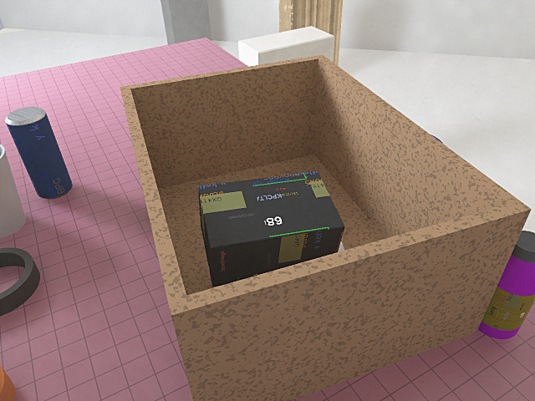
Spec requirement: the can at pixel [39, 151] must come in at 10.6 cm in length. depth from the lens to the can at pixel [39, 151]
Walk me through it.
Physical size ≈ 14.0 cm
Edge pixels: (21, 108), (60, 197)
Size in the image = √((60 − 21)² + (197 − 108)²) = 97 px
Focal length ≈ 430 px
Distance from the camera = focal length × physical size ÷ size in the image = 430 × 14.0 ÷ 97 = 62.1 cm
